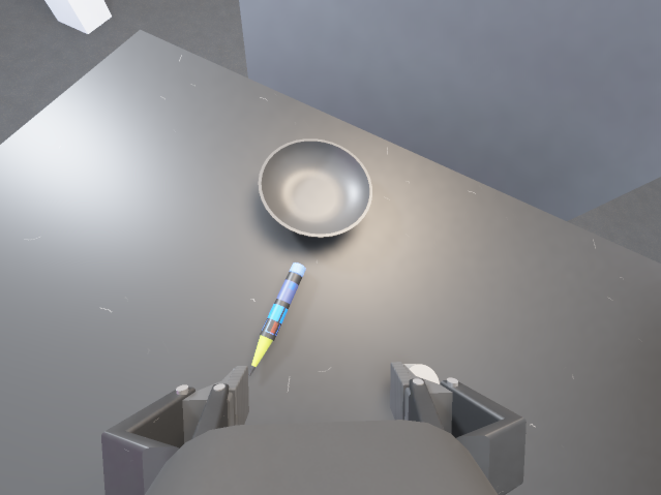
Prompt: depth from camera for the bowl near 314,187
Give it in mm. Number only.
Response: 315

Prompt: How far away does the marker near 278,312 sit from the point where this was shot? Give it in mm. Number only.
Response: 250

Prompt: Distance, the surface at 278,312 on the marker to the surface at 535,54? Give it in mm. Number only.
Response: 540

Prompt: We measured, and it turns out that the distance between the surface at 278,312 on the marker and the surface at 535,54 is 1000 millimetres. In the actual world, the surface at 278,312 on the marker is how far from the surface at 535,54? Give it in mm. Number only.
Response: 1000

